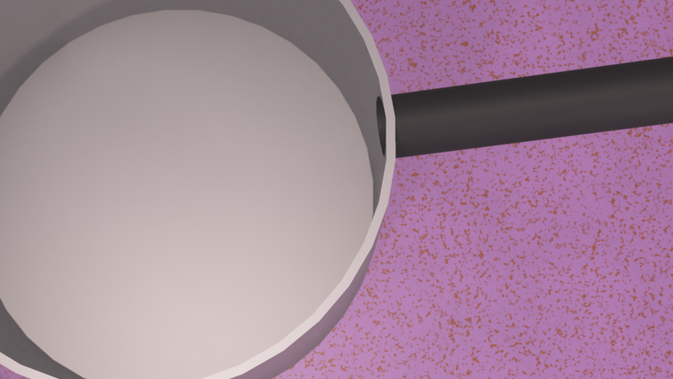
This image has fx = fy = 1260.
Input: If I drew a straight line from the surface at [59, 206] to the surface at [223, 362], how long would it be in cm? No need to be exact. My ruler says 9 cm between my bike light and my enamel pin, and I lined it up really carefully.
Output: ~9 cm
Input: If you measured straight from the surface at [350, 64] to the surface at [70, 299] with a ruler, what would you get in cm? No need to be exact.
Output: ~15 cm
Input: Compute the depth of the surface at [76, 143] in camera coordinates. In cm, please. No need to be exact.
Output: ~51 cm
